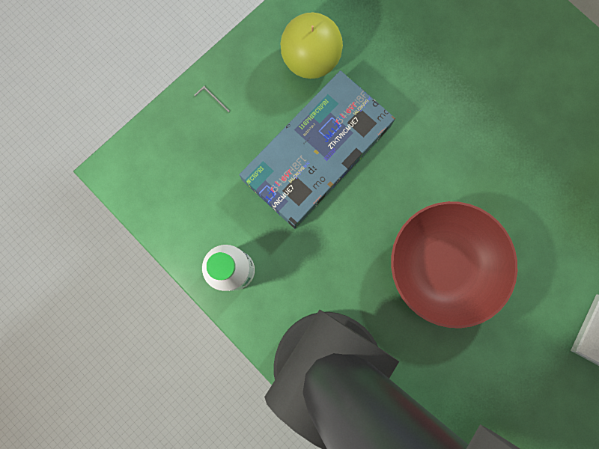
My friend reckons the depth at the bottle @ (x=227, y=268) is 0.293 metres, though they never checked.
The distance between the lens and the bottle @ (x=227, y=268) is 0.507 metres.
